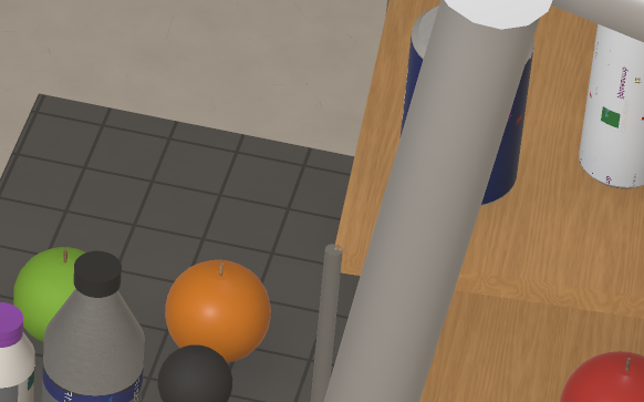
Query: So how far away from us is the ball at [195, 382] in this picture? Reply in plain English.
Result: Relative to the camera, the ball at [195, 382] sits at a depth of 275 centimeters.
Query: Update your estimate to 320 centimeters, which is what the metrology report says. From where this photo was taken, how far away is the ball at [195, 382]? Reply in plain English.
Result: The ball at [195, 382] is at a depth of 320 centimeters.
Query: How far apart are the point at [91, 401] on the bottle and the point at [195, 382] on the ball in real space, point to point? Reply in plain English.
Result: Going straight from the point at [91, 401] on the bottle to the point at [195, 382] on the ball covers 17 centimeters.
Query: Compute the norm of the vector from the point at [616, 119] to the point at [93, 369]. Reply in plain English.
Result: The segment joining the point at [616, 119] and the point at [93, 369] has a length of 43 centimeters.
